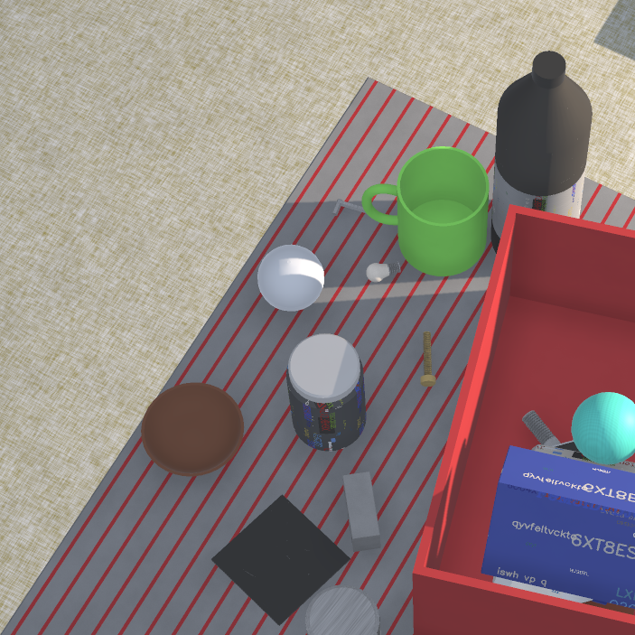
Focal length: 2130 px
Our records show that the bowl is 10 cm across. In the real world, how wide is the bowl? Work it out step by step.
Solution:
Physical size = 10.0 cm (your figure)
There's nothing to calculate: the width is 10.0 cm.
